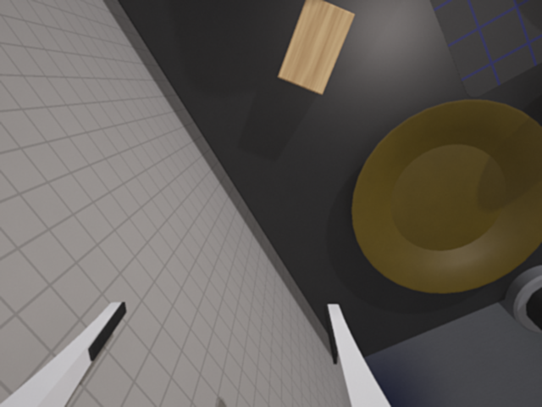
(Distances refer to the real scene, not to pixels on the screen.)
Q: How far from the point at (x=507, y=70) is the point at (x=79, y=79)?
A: Going straight from the point at (x=79, y=79) to the point at (x=507, y=70) covers 40.5 centimetres.
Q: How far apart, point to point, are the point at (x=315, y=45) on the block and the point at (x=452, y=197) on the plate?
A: As the crow flies, the point at (x=315, y=45) on the block to the point at (x=452, y=197) on the plate is 23.5 centimetres.
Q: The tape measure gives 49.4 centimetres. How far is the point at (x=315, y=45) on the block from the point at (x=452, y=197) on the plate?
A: From the point at (x=315, y=45) on the block to the point at (x=452, y=197) on the plate it is 49.4 centimetres.
